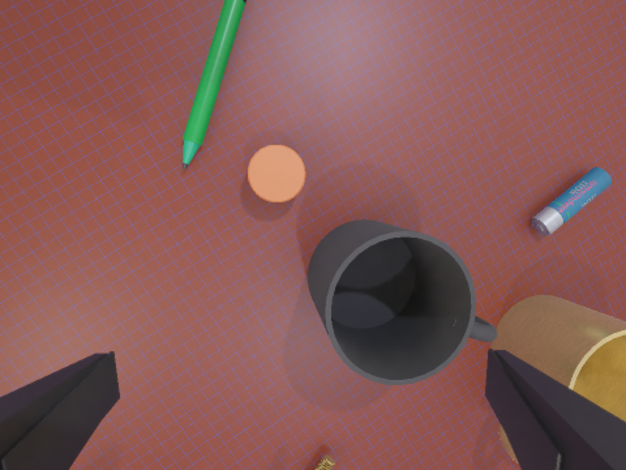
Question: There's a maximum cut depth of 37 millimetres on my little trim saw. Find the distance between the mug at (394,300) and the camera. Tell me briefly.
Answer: 331 millimetres.

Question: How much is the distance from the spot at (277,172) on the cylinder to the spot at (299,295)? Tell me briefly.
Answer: They're about 94 millimetres apart.

